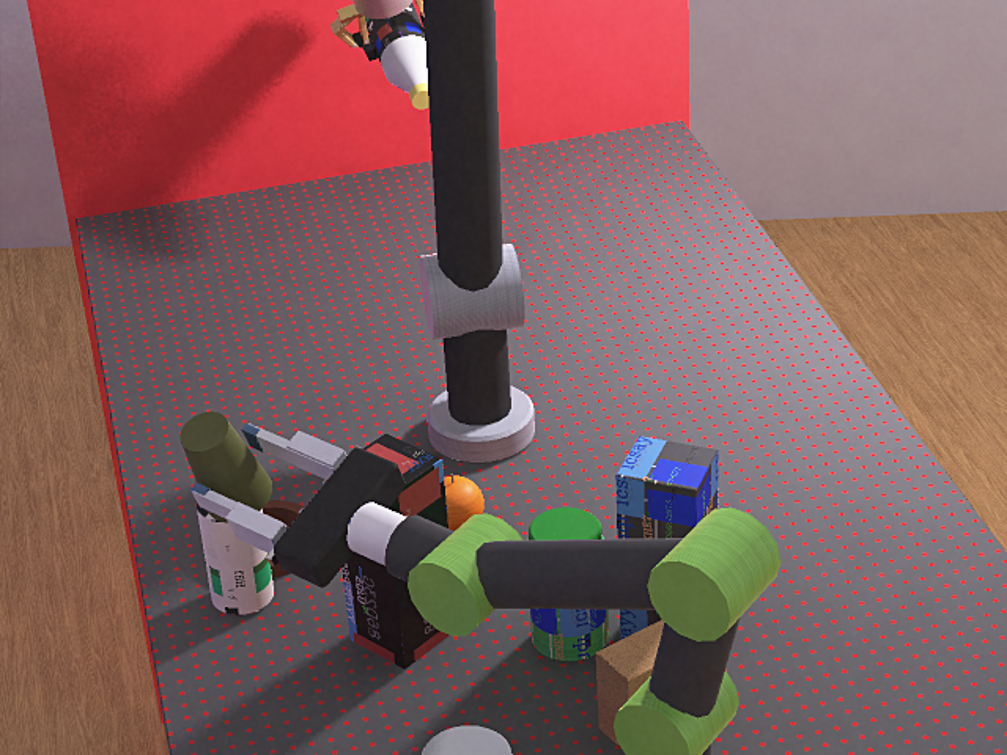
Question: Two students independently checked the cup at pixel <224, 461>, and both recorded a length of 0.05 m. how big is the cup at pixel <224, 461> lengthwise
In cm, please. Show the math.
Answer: Physical size ≈ 5.0 cm (as stated)
So the length is 5.0 cm.
